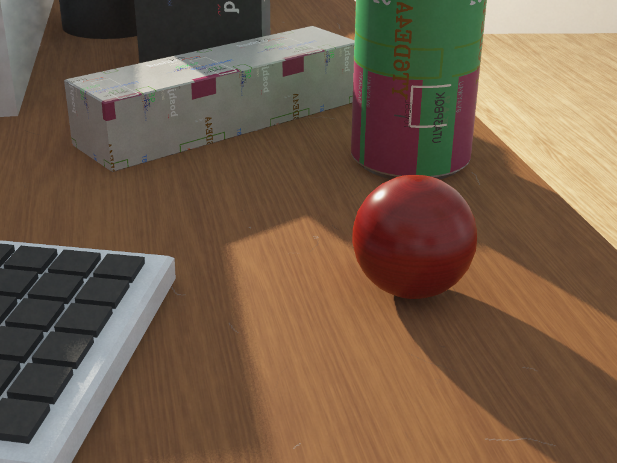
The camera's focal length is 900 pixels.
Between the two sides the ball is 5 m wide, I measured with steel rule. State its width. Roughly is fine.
Roughly 5 cm. The 5 m figure must have the wrong number or unit.

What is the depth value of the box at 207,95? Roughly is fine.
~50 cm

